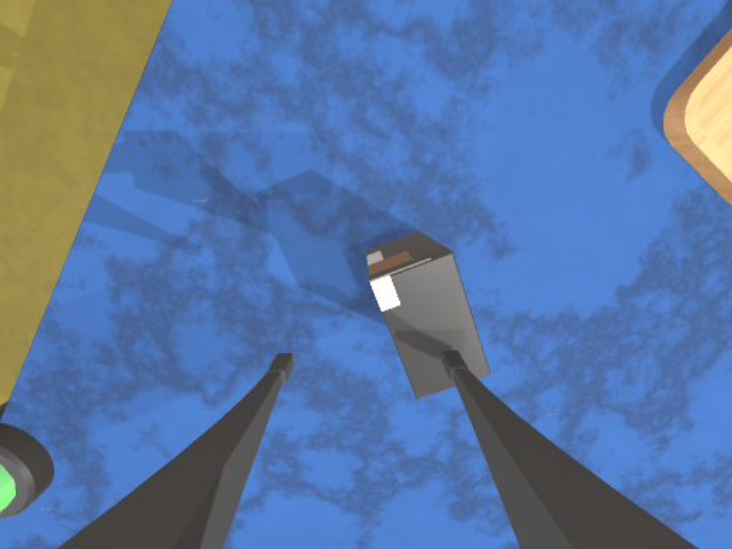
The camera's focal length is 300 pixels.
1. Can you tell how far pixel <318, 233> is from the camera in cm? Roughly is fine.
22
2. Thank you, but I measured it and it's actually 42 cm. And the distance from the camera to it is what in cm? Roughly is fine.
42
